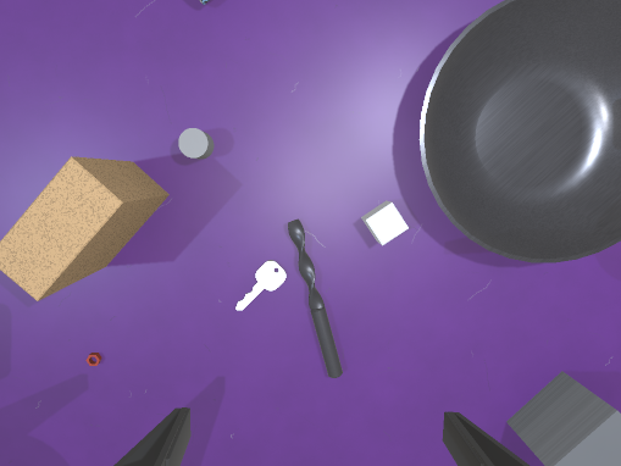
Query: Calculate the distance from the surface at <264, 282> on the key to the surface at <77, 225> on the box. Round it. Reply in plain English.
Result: In the real scene, the surface at <264, 282> on the key and the surface at <77, 225> on the box are separated by 15 centimeters, point to point.
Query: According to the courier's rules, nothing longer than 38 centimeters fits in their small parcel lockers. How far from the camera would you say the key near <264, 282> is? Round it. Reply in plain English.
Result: The z-distance from the camera to the key near <264, 282> is 35 centimeters.
